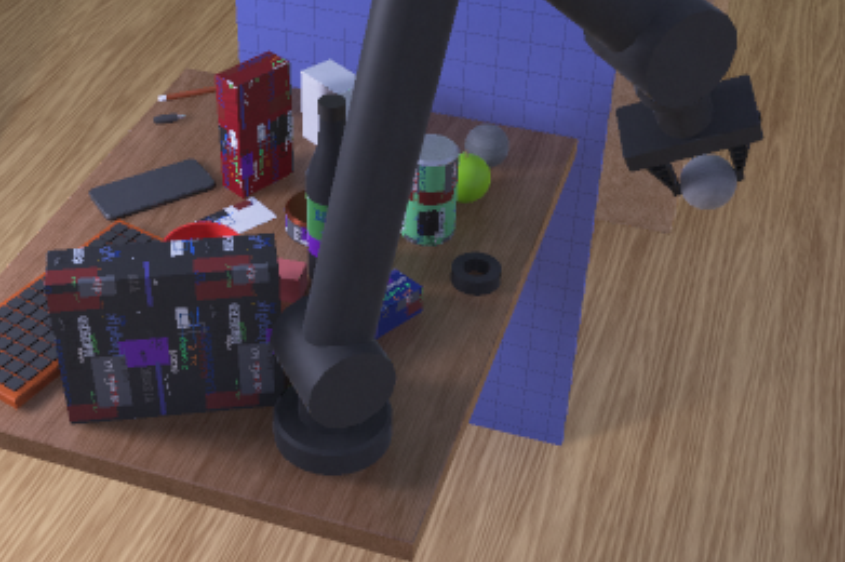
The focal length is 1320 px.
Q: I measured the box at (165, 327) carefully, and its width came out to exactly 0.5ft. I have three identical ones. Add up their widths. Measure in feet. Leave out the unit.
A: 1.5
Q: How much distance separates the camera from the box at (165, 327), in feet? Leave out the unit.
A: 3
